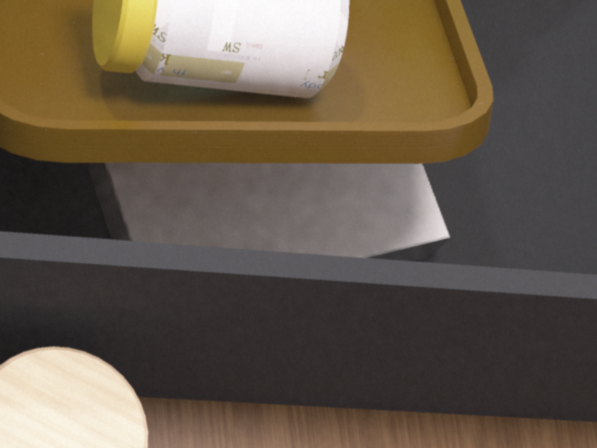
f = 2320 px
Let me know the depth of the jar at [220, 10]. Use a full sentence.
Along the camera's viewing axis, the jar at [220, 10] is 38.6 inches out.
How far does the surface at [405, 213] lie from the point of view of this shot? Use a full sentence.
The range from the camera to the surface at [405, 213] is 45 inches.
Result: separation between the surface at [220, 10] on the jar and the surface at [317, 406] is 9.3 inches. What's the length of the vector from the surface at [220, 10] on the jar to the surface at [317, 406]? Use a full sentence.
The distance from the surface at [220, 10] on the jar to the surface at [317, 406] is 9.3 inches.
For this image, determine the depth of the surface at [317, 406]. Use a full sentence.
The distance from the camera to the surface at [317, 406] is 44.4 inches.
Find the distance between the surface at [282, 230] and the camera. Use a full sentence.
Along the camera's viewing axis, the surface at [282, 230] is 44.1 inches out.
